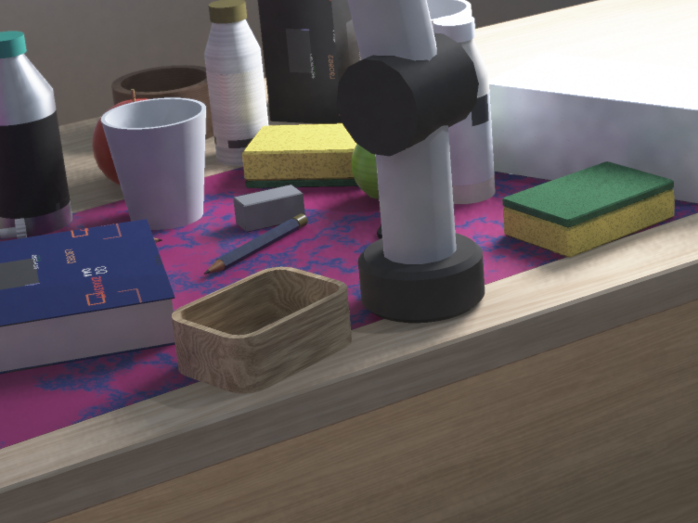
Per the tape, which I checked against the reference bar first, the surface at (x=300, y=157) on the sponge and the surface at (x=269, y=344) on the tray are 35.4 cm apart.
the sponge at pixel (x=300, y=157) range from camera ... 134.3 cm
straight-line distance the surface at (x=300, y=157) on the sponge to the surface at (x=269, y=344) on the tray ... 35.4 cm
